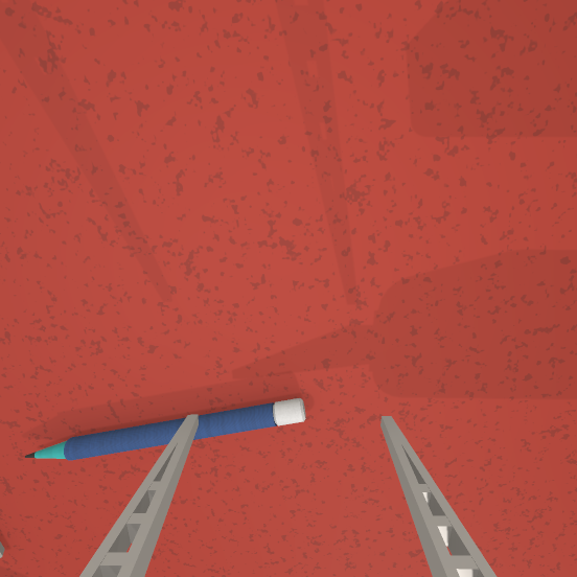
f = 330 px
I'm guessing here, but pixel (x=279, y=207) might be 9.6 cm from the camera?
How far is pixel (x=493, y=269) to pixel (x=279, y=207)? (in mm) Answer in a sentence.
The direct distance between pixel (x=493, y=269) and pixel (x=279, y=207) works out to 83 mm.
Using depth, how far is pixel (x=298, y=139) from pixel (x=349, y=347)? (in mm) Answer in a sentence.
Going straight from pixel (x=298, y=139) to pixel (x=349, y=347) covers 80 mm.
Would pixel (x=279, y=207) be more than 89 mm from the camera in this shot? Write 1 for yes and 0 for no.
1
